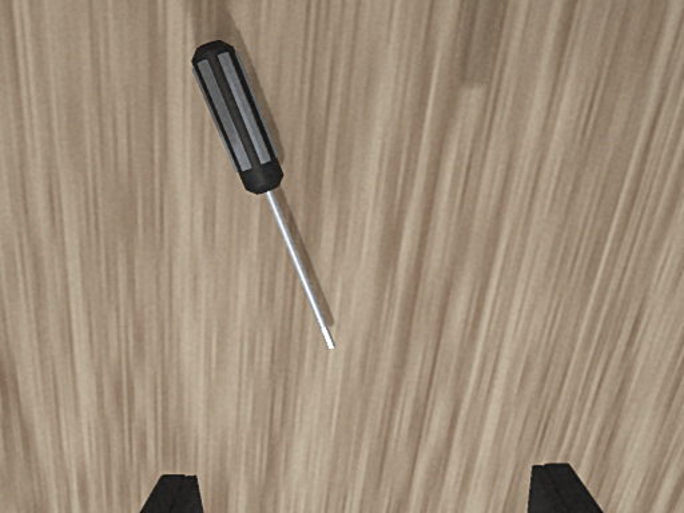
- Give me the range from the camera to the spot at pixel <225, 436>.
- ~216 mm
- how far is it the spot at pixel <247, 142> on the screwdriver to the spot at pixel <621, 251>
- ~154 mm
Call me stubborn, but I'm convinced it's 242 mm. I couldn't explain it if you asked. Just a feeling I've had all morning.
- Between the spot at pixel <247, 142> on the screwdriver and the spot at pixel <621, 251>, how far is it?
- ~154 mm
